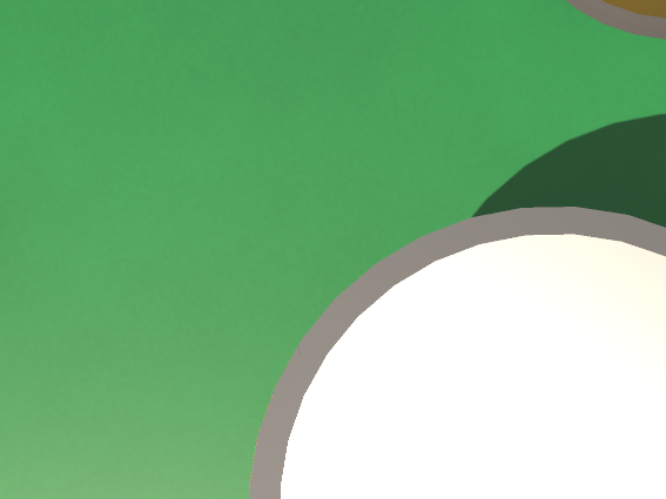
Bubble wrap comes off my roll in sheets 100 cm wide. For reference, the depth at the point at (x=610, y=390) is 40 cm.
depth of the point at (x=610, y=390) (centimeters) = 40
